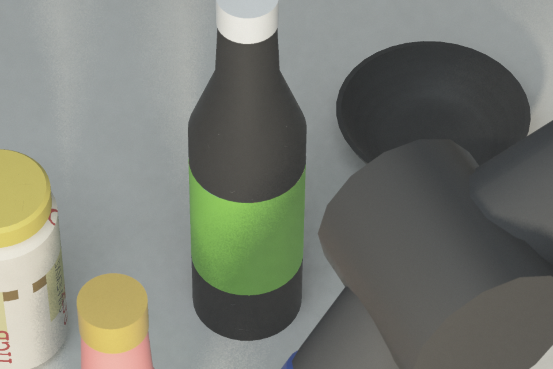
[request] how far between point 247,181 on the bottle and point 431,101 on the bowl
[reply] 0.24 metres
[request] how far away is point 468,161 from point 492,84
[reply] 0.44 metres
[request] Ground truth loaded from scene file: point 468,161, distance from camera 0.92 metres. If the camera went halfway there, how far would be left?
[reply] 0.46 metres
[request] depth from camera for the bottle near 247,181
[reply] 1.15 metres
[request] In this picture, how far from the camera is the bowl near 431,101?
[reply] 1.36 metres
